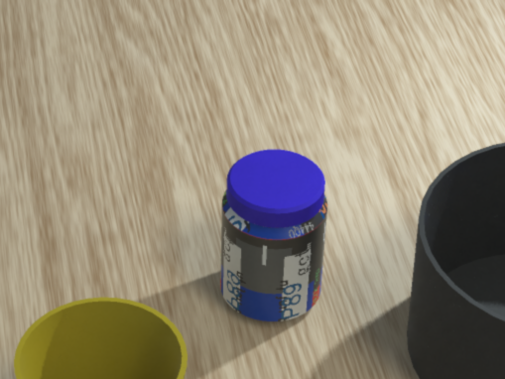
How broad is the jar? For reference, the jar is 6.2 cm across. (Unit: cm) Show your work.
True size: about 6.2 cm, as given
No estimate is needed, so the answer is 6.2 cm.
